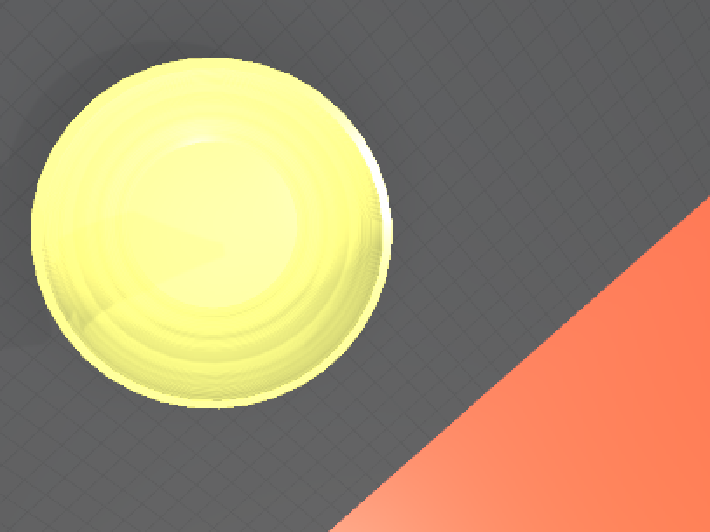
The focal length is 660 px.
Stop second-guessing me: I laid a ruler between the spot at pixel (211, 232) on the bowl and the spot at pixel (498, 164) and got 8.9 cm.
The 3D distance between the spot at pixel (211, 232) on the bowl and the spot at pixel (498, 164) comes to 8.9 cm.
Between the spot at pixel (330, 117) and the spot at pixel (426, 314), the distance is 7.8 cm.
